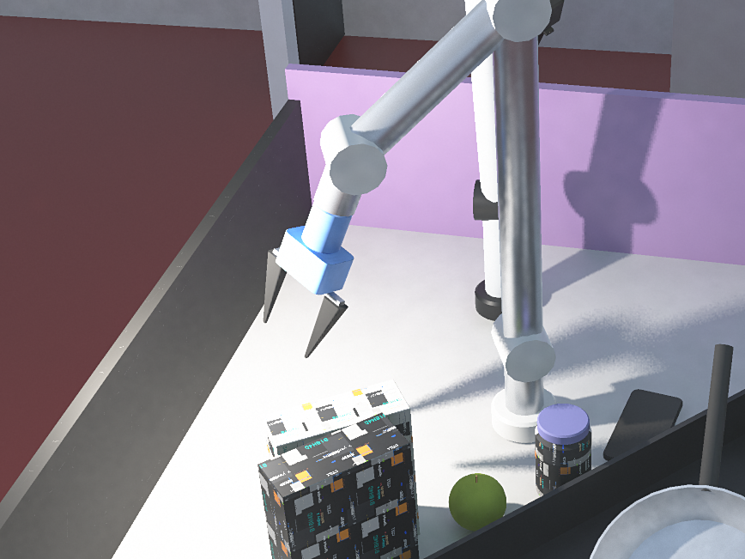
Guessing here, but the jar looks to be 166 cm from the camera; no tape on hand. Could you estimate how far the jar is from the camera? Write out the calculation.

True span ≈ 9.8 cm
Edge pixels: (563, 404), (563, 483)
Span in the image = 483 − 404 = 79 px
Focal length ≈ 1470 px
Depth = focal length × true span ÷ span in the image = 1470 × 9.8 ÷ 79 = 182.4 cm
